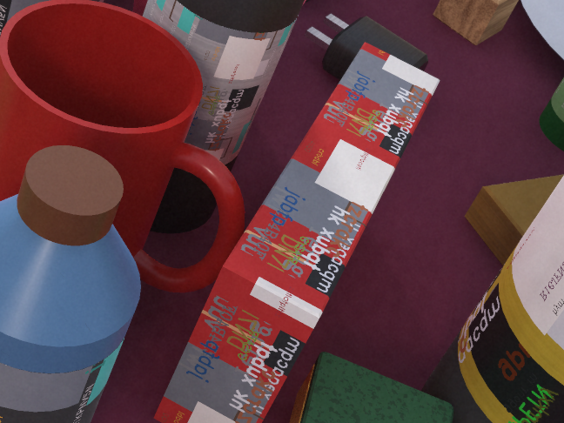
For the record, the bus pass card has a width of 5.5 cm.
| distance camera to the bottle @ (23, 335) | 37.6 cm |
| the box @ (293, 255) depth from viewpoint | 44.9 cm |
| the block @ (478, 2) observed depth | 76.3 cm |
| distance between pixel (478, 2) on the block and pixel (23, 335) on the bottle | 46.2 cm |
